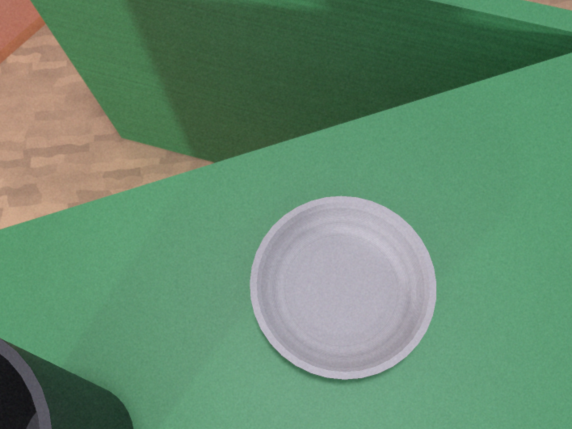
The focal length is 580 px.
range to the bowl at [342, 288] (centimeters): 27
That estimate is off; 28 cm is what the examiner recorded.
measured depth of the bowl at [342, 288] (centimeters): 28
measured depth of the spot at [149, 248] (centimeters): 29
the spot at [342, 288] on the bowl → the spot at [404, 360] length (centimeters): 4
